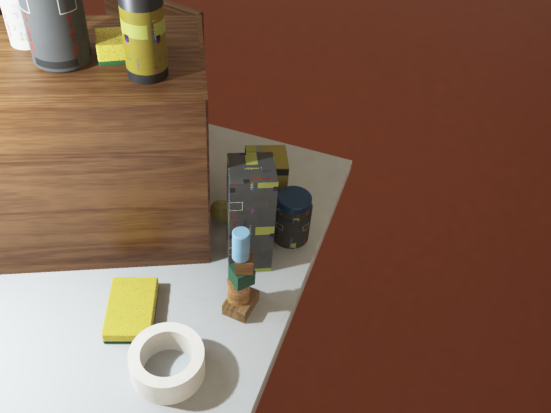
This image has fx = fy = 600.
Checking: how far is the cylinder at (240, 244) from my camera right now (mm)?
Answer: approx. 866 mm
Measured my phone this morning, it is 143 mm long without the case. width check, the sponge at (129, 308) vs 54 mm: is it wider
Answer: yes
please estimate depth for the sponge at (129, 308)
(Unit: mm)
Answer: approx. 949 mm
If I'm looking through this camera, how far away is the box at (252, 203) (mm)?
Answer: approx. 935 mm
